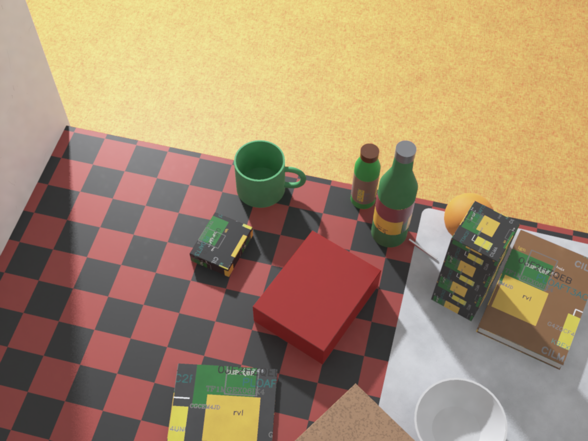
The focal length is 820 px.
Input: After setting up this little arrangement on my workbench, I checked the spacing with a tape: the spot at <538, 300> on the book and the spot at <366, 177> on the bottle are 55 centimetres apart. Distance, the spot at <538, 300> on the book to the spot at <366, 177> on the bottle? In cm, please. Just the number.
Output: 55
